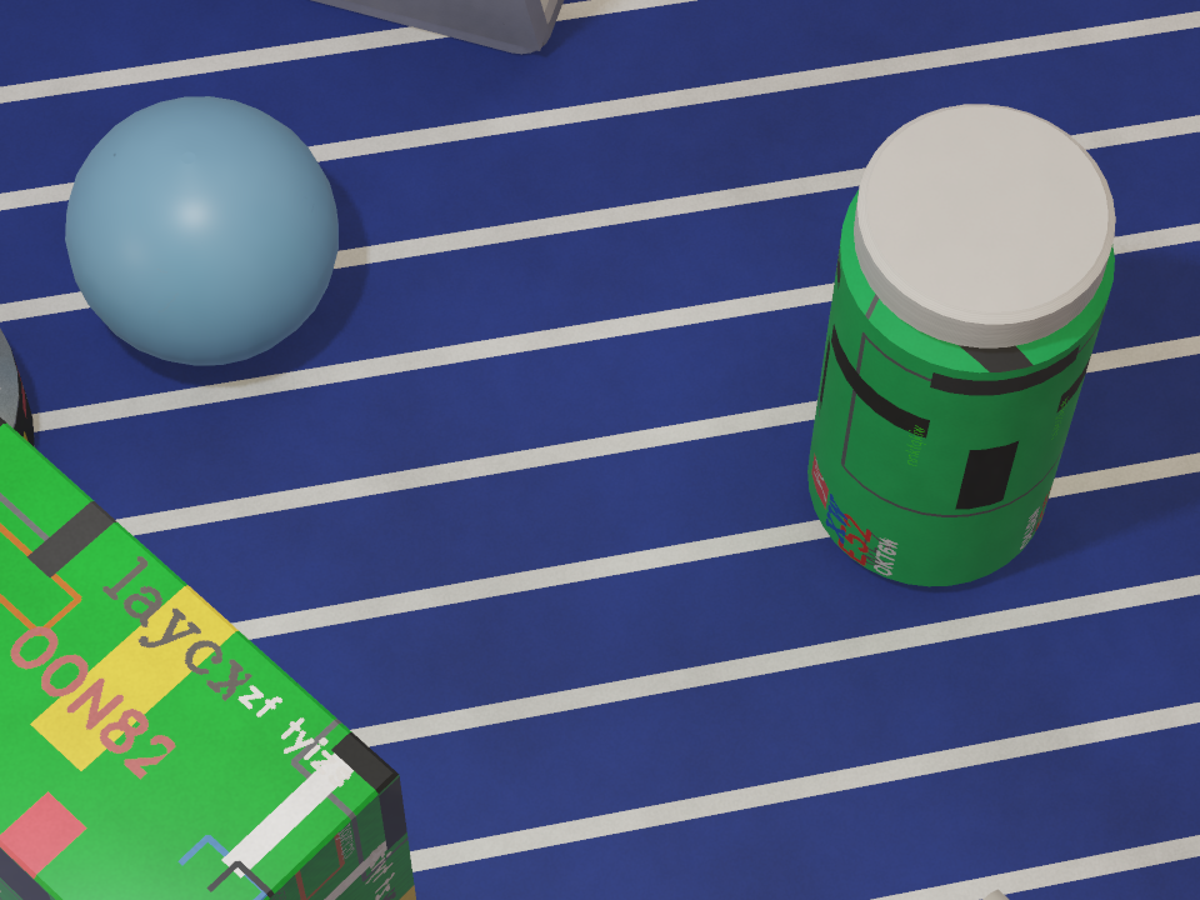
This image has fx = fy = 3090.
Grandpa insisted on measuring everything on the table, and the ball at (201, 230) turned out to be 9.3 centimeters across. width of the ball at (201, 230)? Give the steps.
Real size = 9.3 cm (given)
No estimate is needed, so the answer is 9.3 cm.
